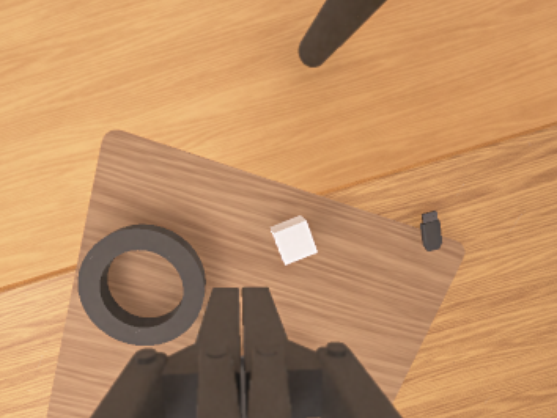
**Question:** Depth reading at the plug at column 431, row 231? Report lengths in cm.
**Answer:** 38.6 cm

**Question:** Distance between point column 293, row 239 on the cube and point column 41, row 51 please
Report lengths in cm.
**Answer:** 114.5 cm

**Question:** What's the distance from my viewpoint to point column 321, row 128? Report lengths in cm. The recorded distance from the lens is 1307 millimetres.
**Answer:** 130.7 cm

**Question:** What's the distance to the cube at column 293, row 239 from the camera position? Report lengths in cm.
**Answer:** 35.9 cm

